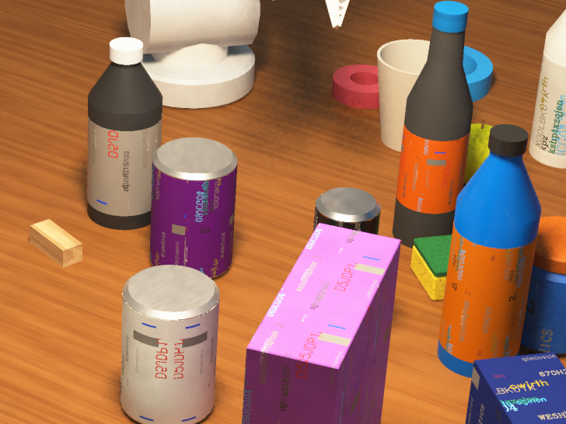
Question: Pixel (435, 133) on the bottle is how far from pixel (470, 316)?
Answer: 0.7 feet

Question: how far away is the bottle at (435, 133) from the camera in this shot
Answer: 5 feet

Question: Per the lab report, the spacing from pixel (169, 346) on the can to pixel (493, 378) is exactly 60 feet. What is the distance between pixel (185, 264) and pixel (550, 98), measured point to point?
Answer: 1.4 feet

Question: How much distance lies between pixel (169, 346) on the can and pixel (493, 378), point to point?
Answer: That 60 feet doesn't fit this picture. I'd estimate 0.8 feet.

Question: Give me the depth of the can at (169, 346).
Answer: 4.3 feet

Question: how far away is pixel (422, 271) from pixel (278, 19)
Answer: 1.9 feet

